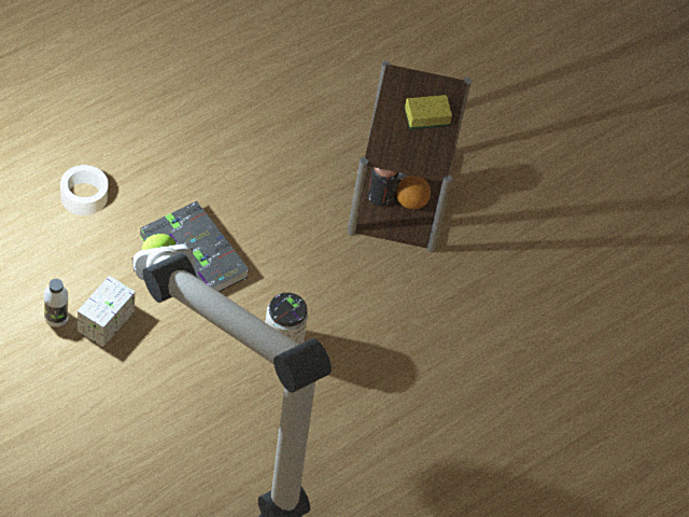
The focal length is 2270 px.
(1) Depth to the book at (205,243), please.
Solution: 5m
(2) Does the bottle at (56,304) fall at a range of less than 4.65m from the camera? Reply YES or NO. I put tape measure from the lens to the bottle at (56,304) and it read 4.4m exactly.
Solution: YES
